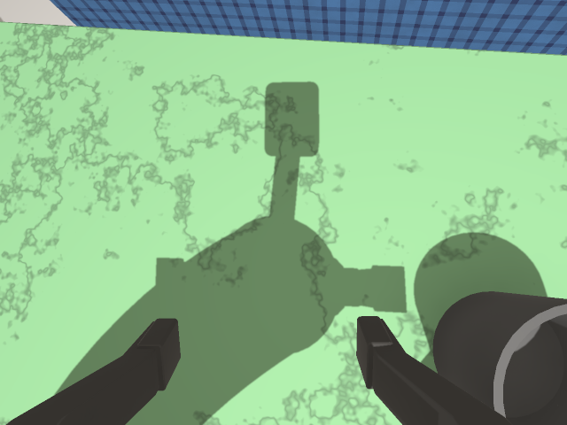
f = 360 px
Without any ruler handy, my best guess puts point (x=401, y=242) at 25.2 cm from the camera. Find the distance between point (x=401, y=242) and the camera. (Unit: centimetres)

Roughly 21 cm from the viewpoint.

